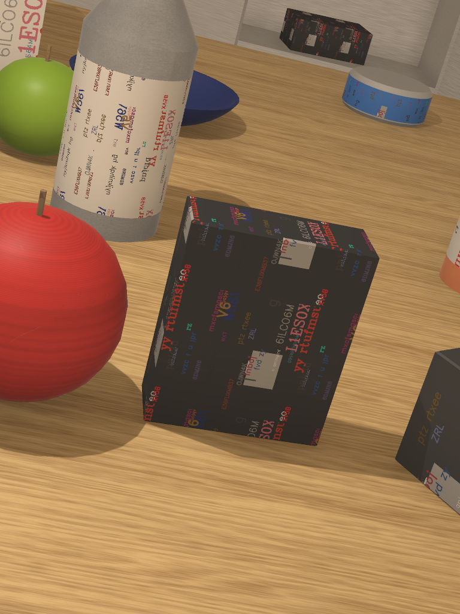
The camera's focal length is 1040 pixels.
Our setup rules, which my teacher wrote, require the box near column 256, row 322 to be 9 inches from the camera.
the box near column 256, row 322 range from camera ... 16 inches
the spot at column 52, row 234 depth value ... 15 inches
